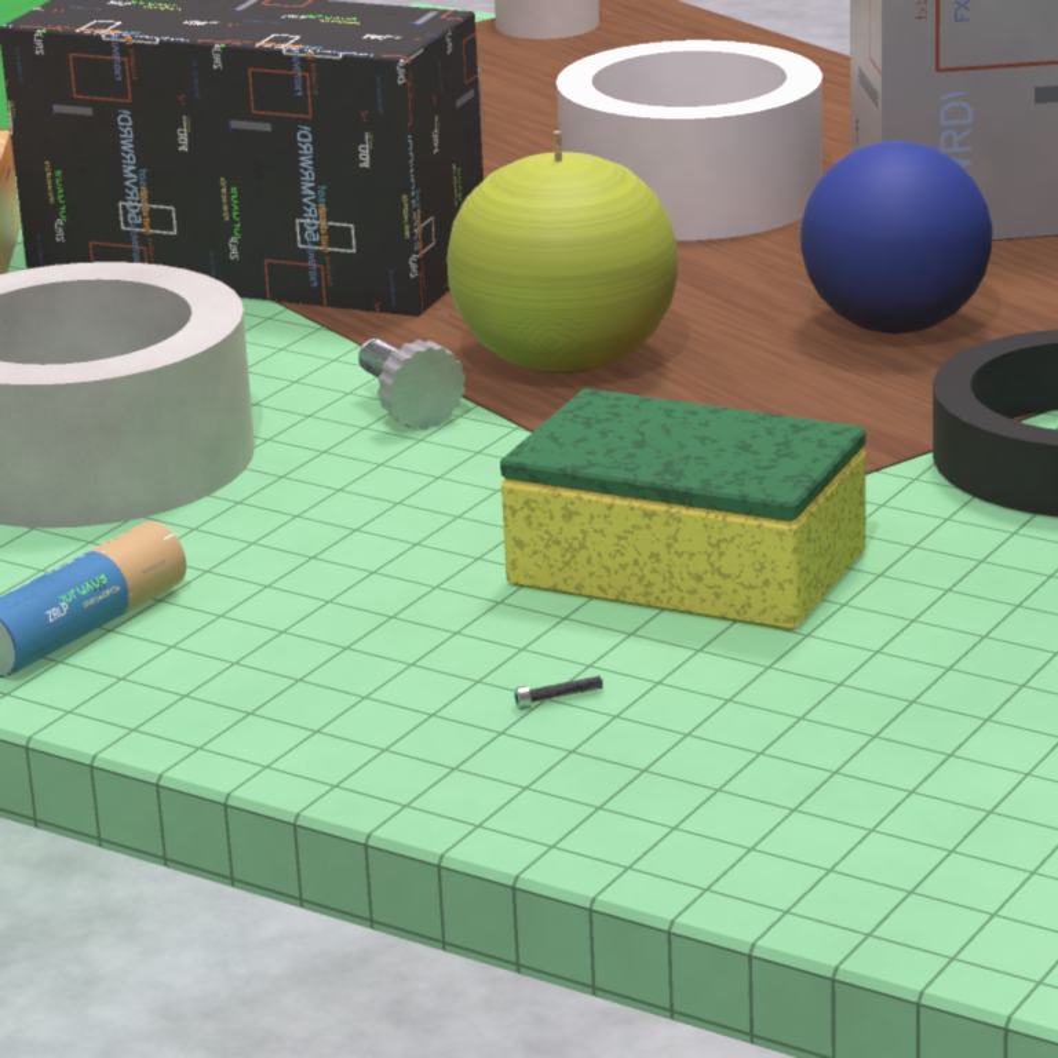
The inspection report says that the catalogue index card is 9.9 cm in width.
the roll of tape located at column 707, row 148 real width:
10 cm.
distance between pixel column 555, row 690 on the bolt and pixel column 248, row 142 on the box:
35 cm.
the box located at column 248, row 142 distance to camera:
117 cm.
